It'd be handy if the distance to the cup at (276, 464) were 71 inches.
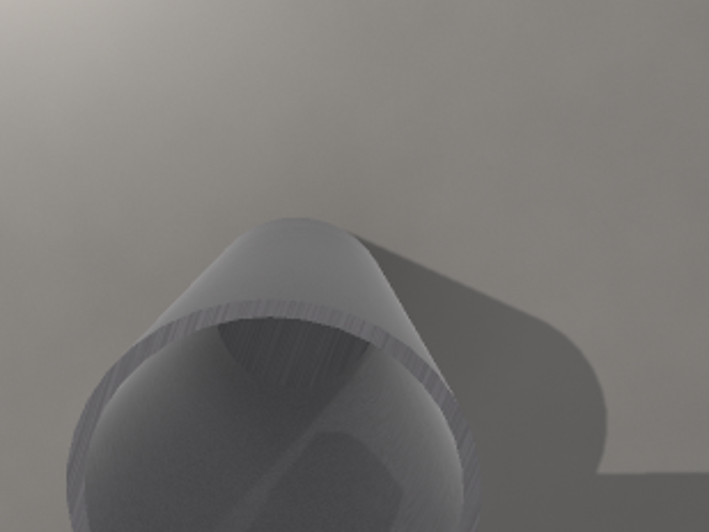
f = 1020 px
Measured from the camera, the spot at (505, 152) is 10 inches away.
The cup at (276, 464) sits 9 inches from the camera.
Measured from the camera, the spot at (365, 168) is 10 inches away.
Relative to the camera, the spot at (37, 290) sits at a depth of 11 inches.
